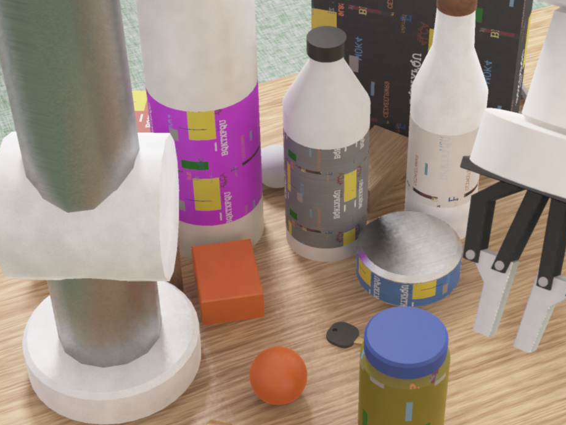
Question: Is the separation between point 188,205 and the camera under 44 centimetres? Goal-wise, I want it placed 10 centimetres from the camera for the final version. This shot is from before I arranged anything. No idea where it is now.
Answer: no

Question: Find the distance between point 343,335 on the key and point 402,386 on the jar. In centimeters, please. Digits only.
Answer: 16

